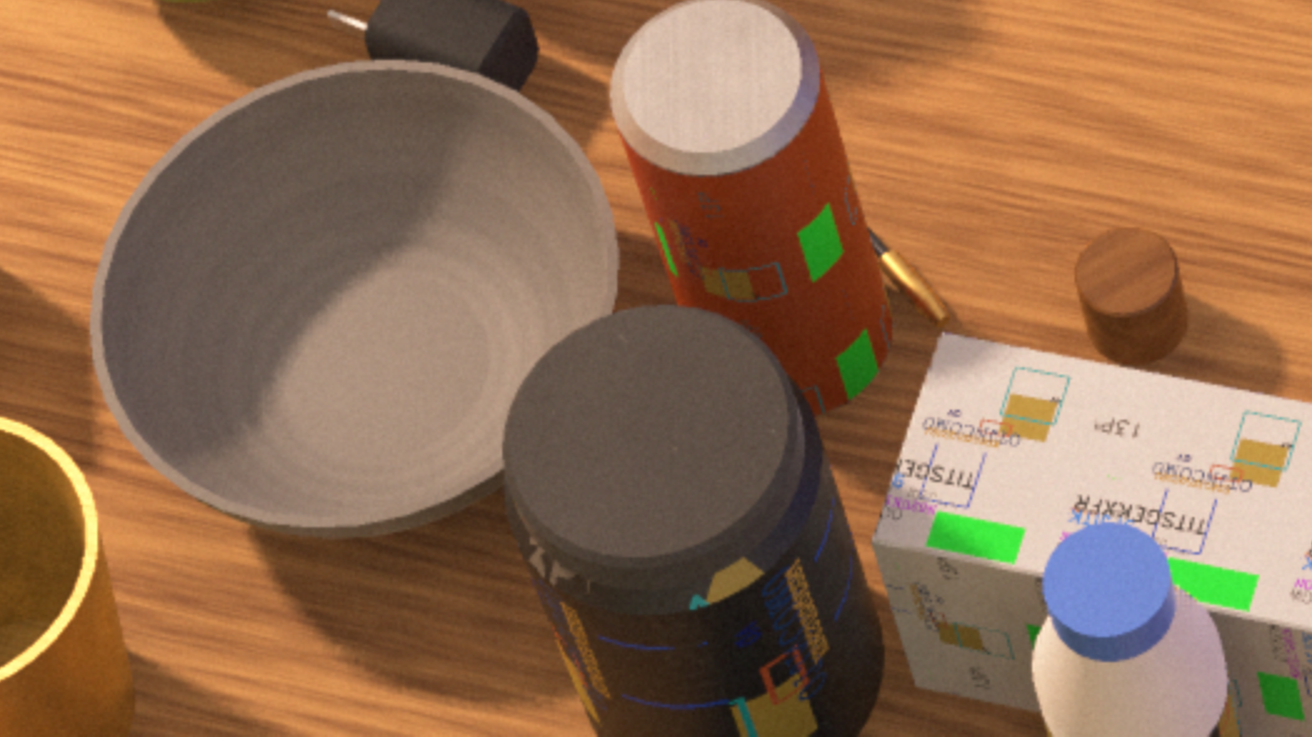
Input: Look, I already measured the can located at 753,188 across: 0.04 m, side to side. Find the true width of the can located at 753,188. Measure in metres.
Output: It's 0.04 m, as stated.
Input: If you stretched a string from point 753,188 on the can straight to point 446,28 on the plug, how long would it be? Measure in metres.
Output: It comes to 0.14 m.
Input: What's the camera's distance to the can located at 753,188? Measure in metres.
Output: Depth: 1.26 m.
